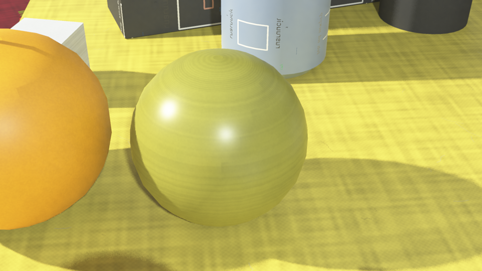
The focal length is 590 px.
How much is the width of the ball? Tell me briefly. About 63 mm.
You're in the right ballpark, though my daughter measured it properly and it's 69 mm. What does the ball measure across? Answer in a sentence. It's 69 mm.
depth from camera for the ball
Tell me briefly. 209 mm from the camera.
